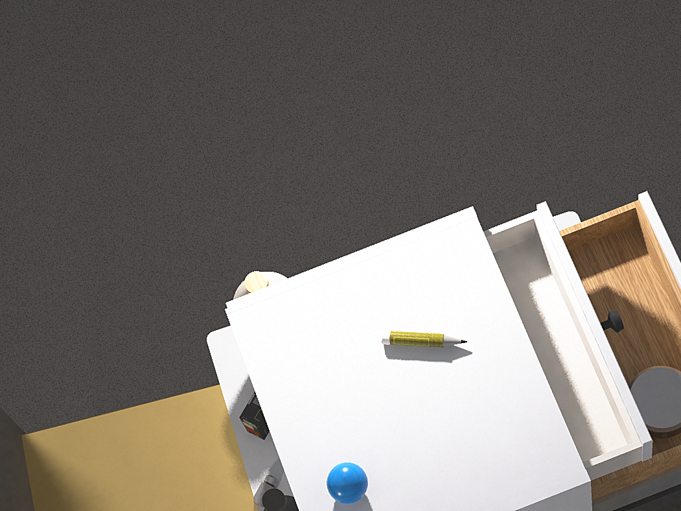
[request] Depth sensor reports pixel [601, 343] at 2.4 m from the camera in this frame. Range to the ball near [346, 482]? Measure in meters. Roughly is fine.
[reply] ~2.3 m
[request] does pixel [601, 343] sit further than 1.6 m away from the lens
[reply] yep
